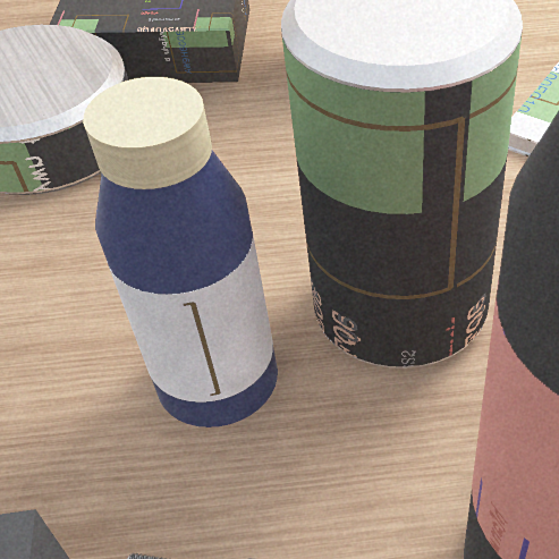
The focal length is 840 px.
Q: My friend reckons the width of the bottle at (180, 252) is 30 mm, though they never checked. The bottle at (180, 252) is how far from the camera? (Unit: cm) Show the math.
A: True span ~ 4.1 cm
Endpoints: (112, 276), (250, 225)
Span in the image = sqrt((250 - 112)**2 + (276 - 225)**2) = 147 px
Distance = focal length * true span / span in the image = 840 * 4.1 / 147 = 23.4 cm
